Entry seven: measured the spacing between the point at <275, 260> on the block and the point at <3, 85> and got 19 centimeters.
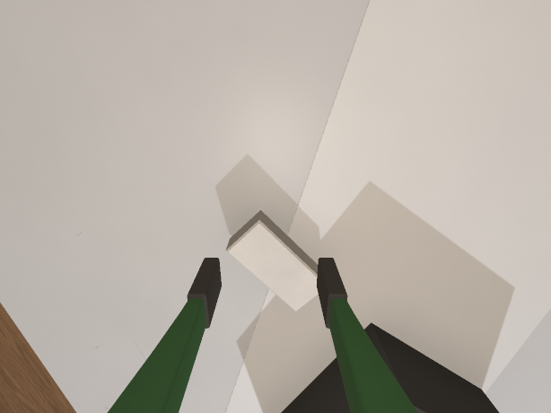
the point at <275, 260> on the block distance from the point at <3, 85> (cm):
19
